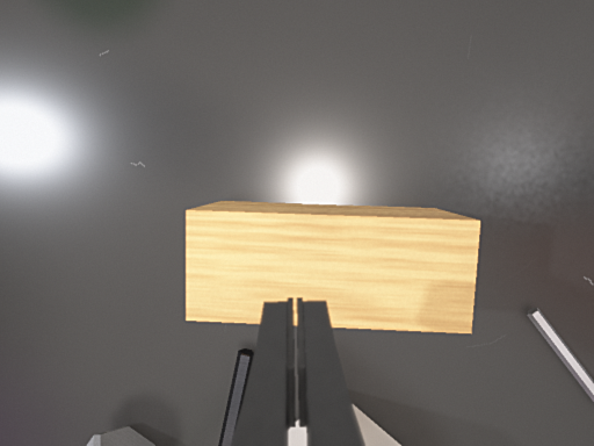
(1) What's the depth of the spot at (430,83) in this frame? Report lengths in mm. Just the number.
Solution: 176
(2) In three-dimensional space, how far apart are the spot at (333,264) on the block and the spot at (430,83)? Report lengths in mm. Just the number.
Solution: 95
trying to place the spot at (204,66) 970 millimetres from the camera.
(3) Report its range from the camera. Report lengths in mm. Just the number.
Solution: 180
